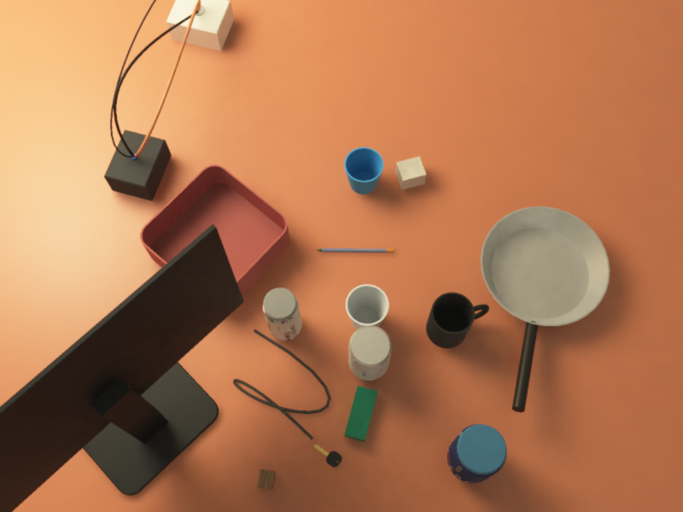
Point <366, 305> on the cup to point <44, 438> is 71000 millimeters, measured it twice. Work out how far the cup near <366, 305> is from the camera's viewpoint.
About 1495 millimeters
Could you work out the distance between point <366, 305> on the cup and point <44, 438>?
Roughly 618 millimeters. The 71000 millimeters figure must have the wrong number or unit.
